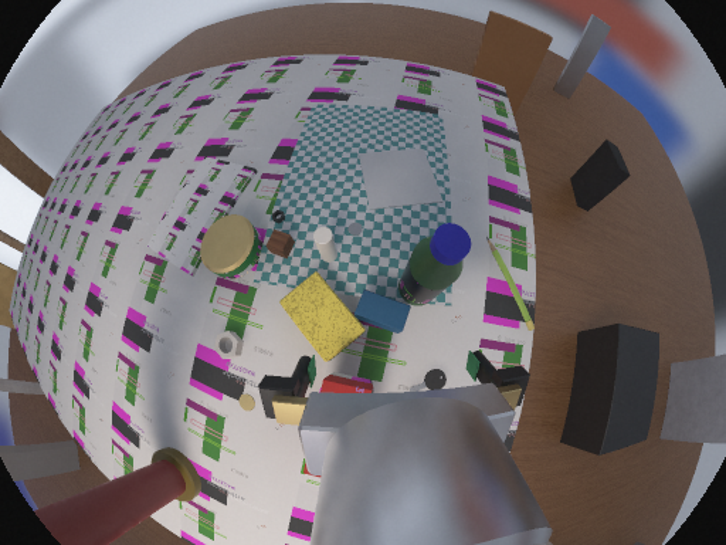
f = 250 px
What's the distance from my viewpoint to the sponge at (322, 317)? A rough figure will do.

Looks like 27 cm.

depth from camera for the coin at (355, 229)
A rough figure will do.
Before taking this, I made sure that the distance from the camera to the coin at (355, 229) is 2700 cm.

About 33 cm, going by the photo. Is 2700 cm a typo?

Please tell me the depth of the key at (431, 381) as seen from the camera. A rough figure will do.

Around 27 cm.

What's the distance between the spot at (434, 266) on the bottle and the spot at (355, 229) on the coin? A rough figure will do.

Around 16 cm.

